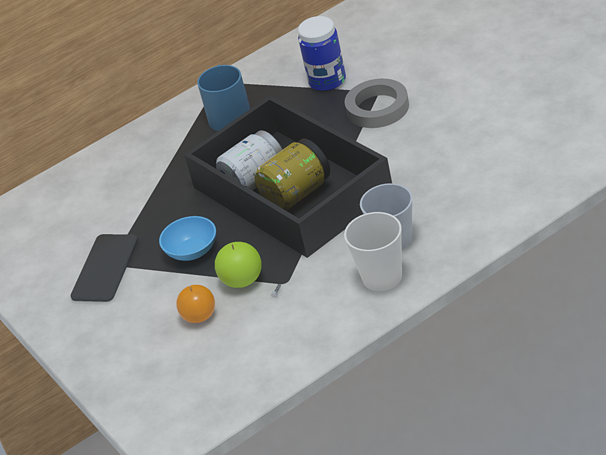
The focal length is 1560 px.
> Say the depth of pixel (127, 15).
10 ft
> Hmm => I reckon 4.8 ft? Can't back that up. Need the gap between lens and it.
10 ft
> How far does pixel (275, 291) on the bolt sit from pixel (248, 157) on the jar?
0.9 ft
